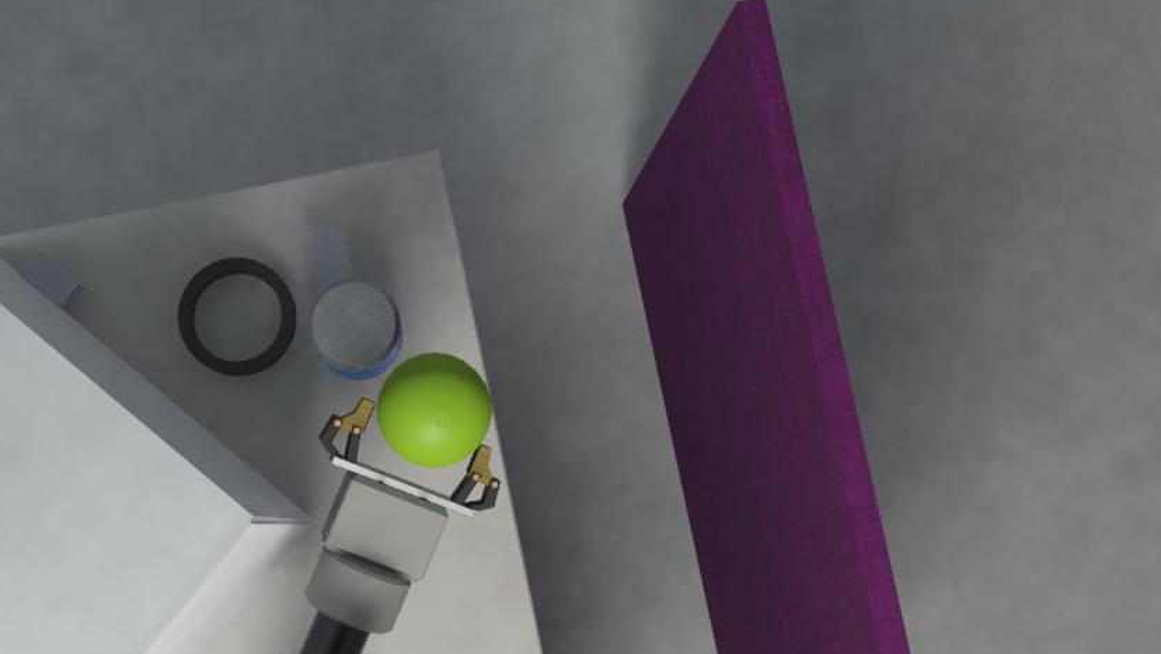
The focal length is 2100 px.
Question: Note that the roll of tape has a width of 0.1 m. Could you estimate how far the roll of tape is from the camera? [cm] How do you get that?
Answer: Real size = 10.0 cm (from the question)
Edges: (178, 317), (296, 317)
Size in the image = 296 - 178 = 118 px
Depth = focal length * real size / size in the image = 2100 * 10.0 / 118 = 178.0 cm
